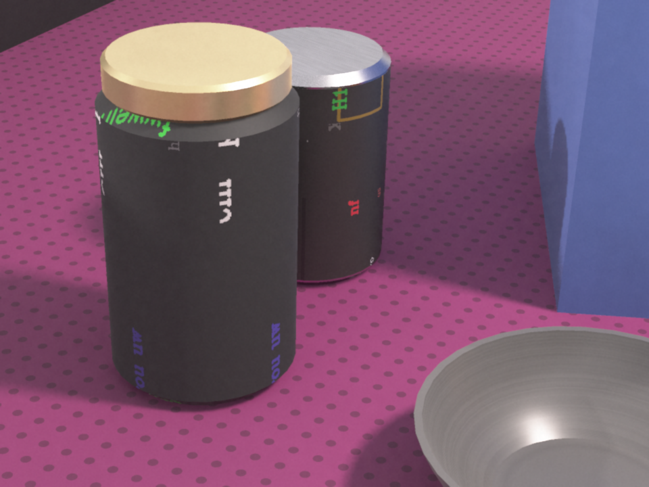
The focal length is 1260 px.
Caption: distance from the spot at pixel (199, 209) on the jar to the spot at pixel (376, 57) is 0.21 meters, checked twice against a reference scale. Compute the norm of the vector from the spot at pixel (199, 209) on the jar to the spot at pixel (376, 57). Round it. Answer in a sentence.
Measured in 3D, the distance from the spot at pixel (199, 209) on the jar to the spot at pixel (376, 57) is 0.21 meters.
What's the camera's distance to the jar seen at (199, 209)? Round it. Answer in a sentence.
The distance from the camera to the jar seen at (199, 209) is 0.67 meters.
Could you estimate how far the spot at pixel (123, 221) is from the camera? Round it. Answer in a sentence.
The distance from the camera to the spot at pixel (123, 221) is 0.69 meters.
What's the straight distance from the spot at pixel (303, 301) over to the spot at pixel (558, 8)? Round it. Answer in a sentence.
A straight line from the spot at pixel (303, 301) to the spot at pixel (558, 8) would be 0.31 meters long.
